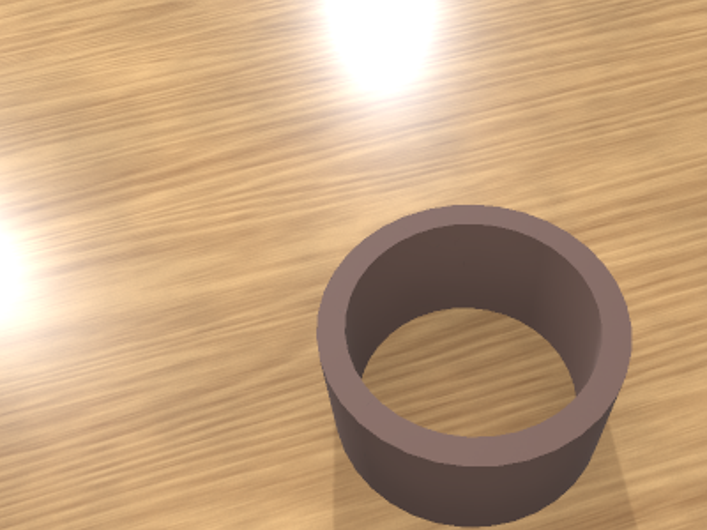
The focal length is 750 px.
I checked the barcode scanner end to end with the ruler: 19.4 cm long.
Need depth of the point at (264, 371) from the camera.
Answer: That's 27.3 cm.
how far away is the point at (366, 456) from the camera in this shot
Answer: The camera is 22.1 cm from the point at (366, 456).
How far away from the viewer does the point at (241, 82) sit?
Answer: Looks like 37.7 cm.
